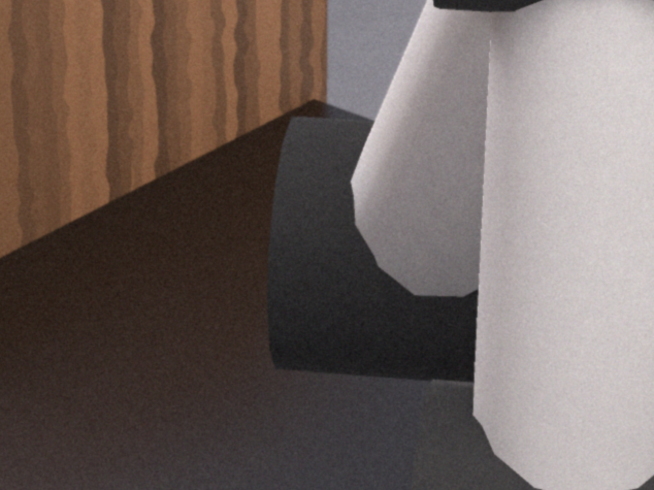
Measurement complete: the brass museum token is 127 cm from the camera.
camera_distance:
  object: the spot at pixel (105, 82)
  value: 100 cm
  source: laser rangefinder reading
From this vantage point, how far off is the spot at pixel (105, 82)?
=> 100 cm.
